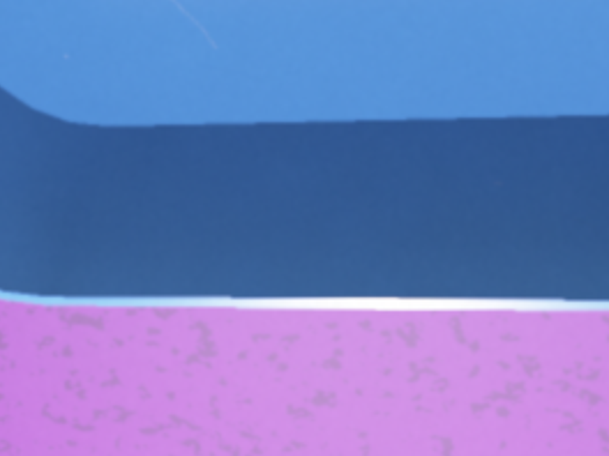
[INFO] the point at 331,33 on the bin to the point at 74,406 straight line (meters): 0.16
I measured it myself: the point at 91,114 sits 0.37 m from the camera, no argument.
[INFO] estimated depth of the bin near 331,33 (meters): 0.35
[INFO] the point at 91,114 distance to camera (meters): 0.37
